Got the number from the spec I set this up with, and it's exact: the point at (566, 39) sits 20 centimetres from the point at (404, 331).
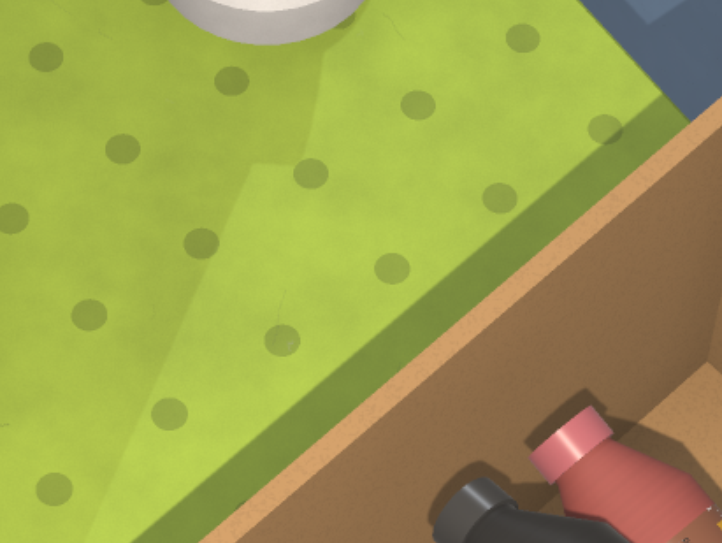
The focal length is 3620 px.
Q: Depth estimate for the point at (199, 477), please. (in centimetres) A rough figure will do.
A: 183 centimetres
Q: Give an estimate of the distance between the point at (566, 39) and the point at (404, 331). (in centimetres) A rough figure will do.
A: 20 centimetres
